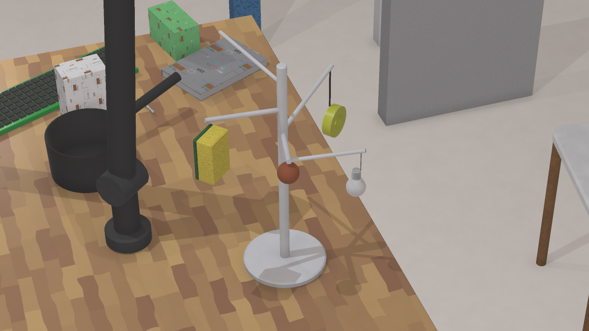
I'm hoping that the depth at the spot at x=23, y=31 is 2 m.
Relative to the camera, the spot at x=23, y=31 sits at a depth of 4.68 m.
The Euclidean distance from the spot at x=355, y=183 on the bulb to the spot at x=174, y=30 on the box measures 0.85 m.
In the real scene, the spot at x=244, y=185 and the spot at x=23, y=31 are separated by 2.17 m, point to point.
